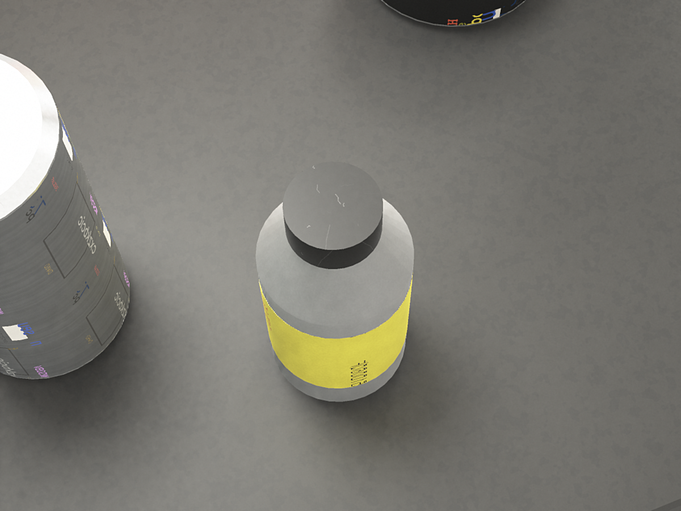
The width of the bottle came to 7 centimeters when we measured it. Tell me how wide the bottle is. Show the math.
True size = 7.0 cm (as stated)
There's nothing to calculate: the width is 7.0 cm.
